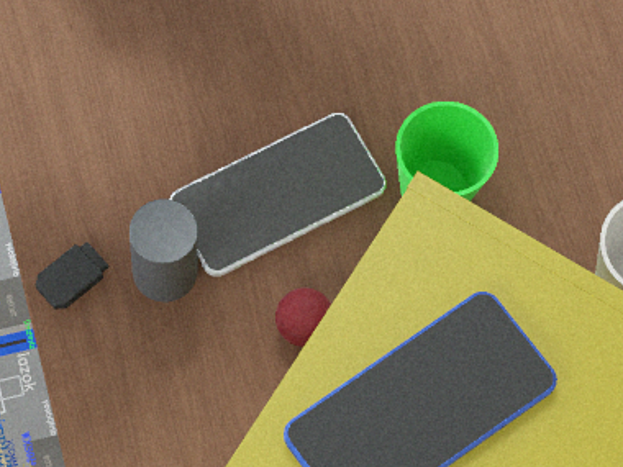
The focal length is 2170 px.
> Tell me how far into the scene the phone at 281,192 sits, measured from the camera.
59 in
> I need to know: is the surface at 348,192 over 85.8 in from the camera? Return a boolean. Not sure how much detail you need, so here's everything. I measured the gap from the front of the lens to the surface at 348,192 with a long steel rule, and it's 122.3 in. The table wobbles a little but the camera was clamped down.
true
